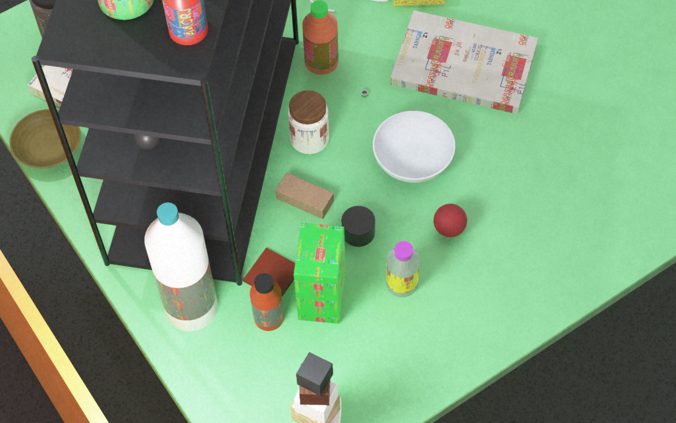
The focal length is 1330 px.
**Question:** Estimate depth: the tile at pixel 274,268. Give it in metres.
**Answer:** 2.22 m

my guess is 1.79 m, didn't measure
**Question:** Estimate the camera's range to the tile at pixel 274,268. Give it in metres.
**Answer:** 2.22 m

